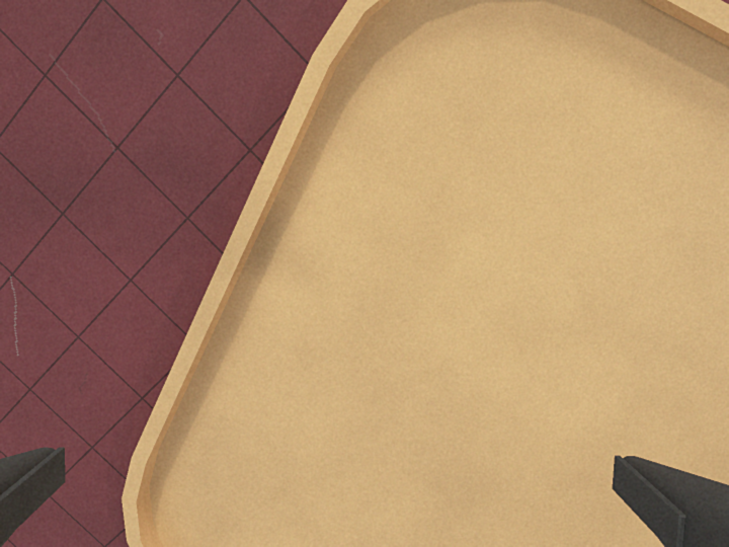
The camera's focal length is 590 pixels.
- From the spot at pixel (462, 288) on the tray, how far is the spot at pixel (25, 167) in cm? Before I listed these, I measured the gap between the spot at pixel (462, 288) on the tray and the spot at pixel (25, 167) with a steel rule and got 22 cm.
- 22 cm
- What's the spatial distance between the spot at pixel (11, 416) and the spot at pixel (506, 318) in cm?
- 27.6 cm
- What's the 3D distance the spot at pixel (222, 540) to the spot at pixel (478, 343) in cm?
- 18.2 cm
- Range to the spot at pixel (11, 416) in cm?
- 33.2 cm
